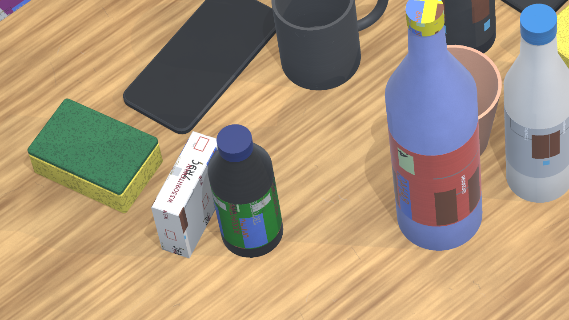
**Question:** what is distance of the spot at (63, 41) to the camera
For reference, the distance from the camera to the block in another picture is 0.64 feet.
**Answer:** 7.4 feet

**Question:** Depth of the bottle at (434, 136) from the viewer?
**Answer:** 6.4 feet

